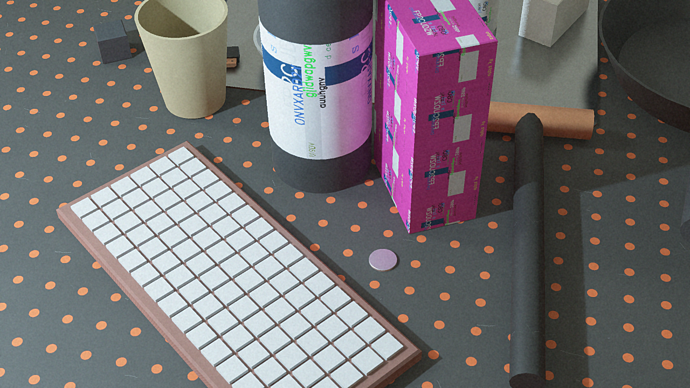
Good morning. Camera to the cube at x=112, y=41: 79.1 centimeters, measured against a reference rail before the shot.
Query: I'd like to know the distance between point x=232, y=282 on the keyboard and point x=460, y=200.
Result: 17 centimeters
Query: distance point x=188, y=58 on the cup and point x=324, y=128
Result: 13 centimeters
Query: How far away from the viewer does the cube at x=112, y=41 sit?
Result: 79.1 centimeters
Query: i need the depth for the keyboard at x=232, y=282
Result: 60.8 centimeters
